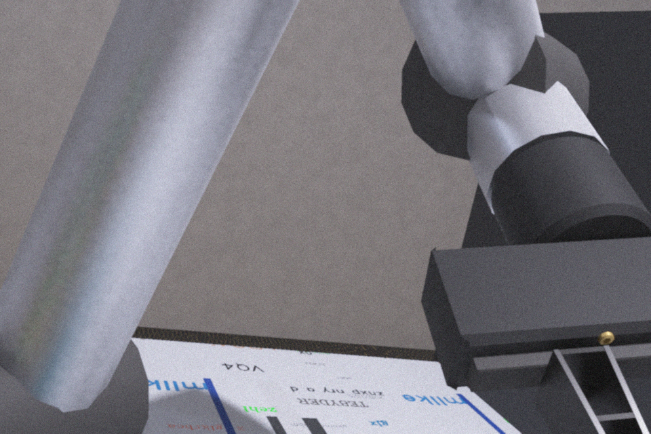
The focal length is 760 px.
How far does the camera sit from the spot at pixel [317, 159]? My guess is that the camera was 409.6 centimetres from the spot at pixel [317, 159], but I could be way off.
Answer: ~310.2 centimetres
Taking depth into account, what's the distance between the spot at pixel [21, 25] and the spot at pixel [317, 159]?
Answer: ~120.6 centimetres
